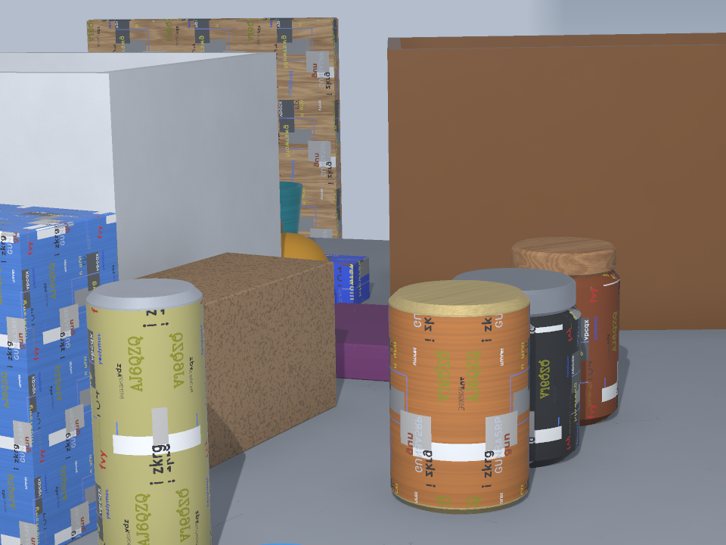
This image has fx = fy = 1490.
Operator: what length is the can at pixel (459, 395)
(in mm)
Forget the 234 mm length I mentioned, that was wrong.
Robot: 124 mm
